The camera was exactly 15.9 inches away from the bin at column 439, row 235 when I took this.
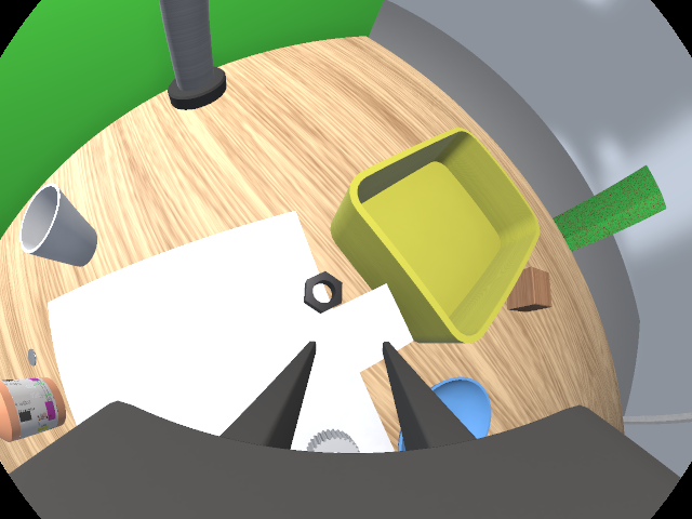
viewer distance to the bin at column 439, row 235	15.9 inches
